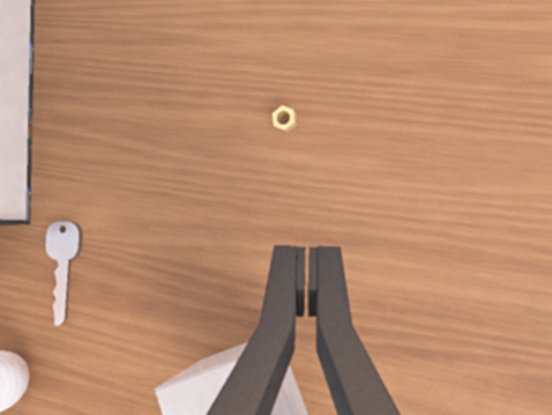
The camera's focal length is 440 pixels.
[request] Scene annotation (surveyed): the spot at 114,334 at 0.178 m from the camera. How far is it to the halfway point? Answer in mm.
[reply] 89 mm
